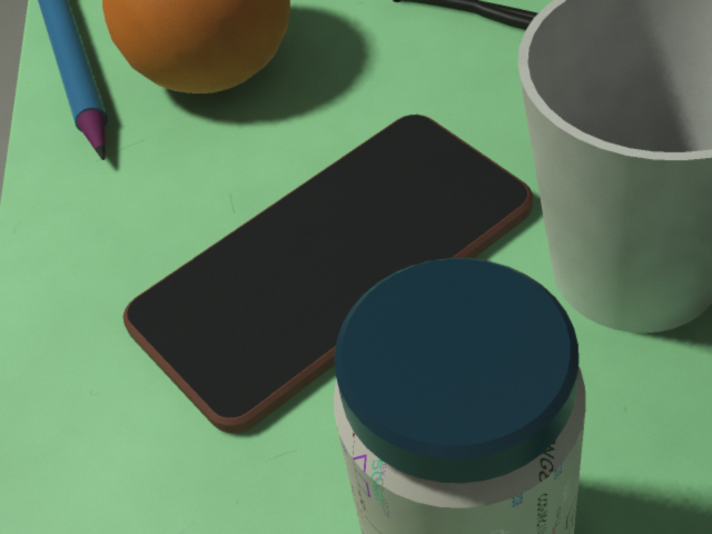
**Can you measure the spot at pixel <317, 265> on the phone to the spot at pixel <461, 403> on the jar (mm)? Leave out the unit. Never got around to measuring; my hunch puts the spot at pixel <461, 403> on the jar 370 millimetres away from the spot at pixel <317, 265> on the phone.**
170

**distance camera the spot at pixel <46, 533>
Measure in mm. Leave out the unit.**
356

